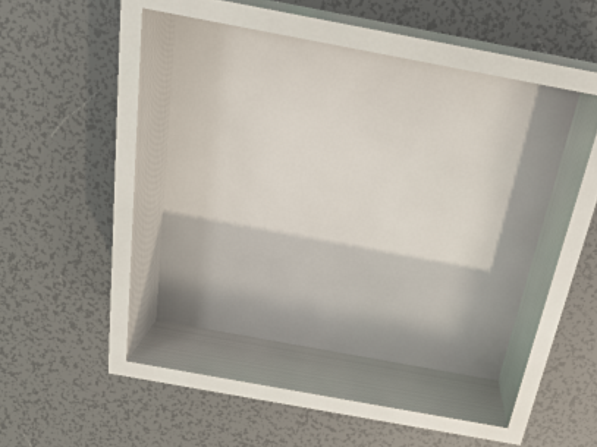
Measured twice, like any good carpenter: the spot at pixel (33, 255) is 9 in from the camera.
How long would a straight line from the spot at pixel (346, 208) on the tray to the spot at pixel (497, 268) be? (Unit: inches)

2 in

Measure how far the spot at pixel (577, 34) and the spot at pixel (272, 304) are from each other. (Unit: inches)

I get 5 in.

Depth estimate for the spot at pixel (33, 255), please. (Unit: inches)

9 in.

